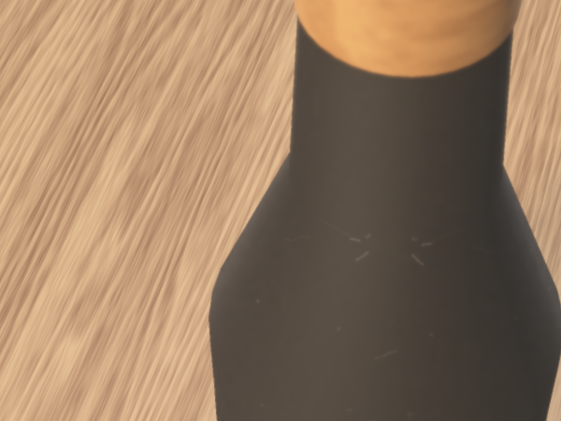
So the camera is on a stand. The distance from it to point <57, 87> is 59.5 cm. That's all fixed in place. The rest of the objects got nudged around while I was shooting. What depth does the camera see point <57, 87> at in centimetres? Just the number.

59.5

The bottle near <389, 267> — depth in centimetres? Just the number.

28.3

